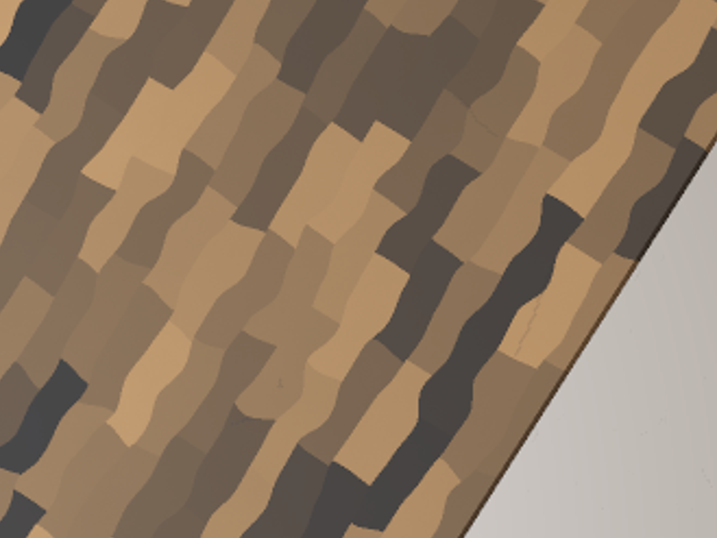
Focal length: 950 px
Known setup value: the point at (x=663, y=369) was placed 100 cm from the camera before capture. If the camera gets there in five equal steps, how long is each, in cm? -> 20 cm
